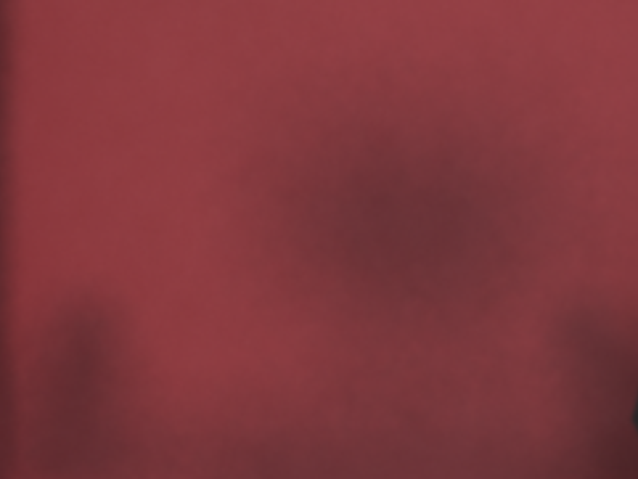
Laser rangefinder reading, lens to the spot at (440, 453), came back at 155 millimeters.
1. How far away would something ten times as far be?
1550 millimeters
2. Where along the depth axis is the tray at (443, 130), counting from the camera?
about 118 millimeters
